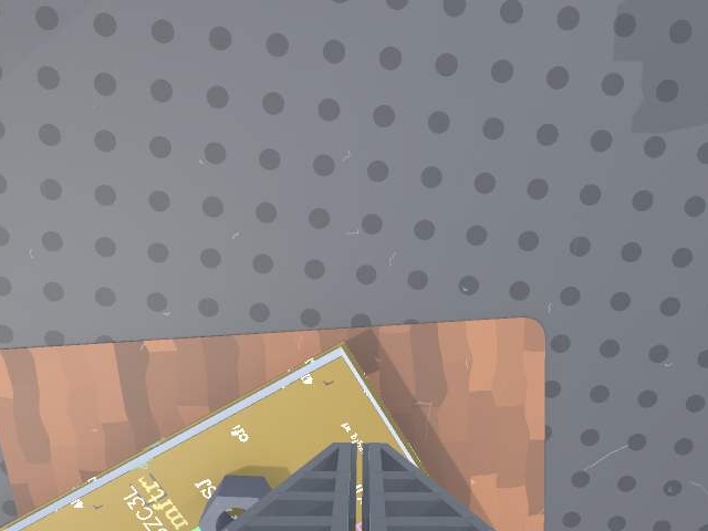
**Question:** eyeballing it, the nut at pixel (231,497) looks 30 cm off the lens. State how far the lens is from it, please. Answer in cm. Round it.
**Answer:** 23 cm.

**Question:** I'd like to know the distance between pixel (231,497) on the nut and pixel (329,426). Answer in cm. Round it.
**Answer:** 4 cm.

